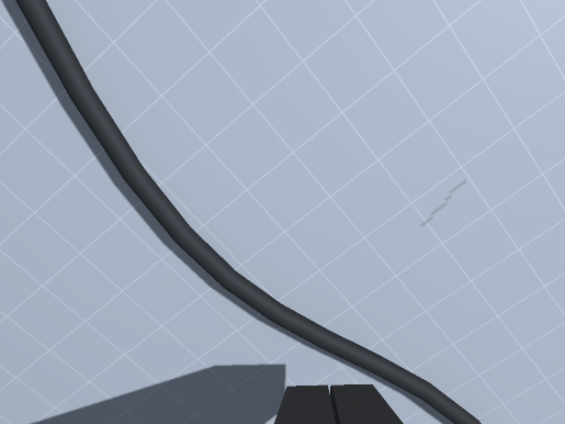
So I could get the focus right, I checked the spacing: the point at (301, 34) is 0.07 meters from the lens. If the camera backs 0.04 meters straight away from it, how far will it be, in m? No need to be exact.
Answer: 0.11 meters
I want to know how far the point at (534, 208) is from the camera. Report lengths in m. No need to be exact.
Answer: 0.08 meters
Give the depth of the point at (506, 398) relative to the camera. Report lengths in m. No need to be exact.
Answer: 0.1 meters
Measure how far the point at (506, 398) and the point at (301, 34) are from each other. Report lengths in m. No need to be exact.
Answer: 0.09 meters
